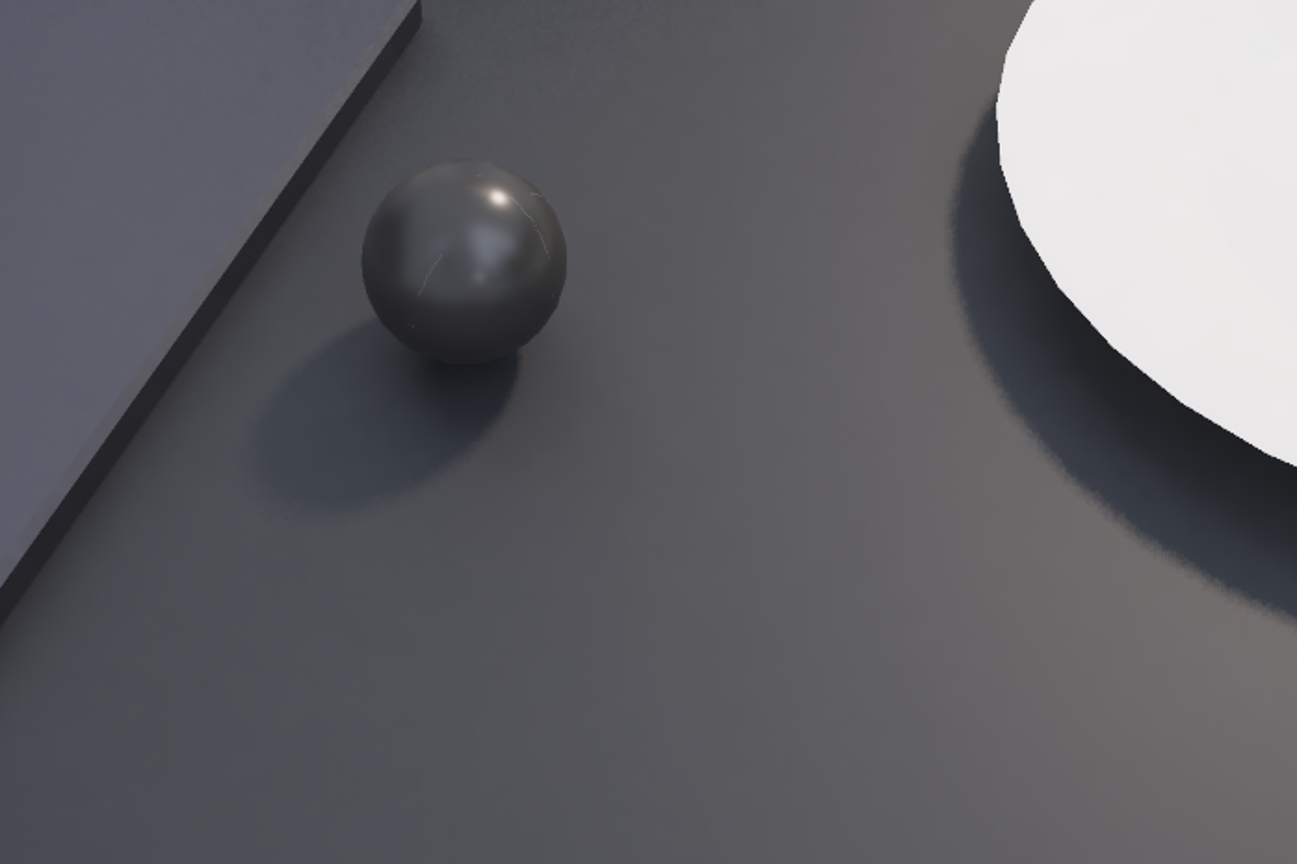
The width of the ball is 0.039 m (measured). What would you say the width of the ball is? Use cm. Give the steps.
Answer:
True size ≈ 3.9 cm (given)
So the width is 3.9 cm.
